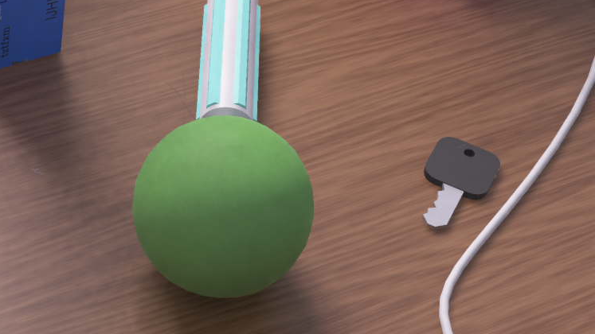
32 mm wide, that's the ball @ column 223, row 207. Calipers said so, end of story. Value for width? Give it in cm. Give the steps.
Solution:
Actual span ≈ 3.2 cm (given)
No estimate is needed, so the answer is 3.2 cm.
